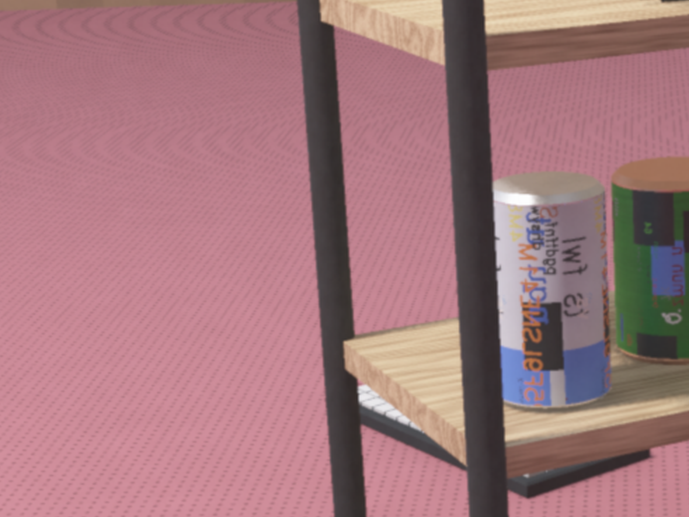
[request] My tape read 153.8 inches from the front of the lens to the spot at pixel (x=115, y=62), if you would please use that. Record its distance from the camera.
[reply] 153.8 inches
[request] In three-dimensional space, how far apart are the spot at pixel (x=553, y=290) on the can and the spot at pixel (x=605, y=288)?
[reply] ~1.5 inches
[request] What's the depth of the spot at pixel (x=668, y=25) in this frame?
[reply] ~40.9 inches
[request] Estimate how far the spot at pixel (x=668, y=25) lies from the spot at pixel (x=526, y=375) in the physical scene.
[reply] ~8.2 inches
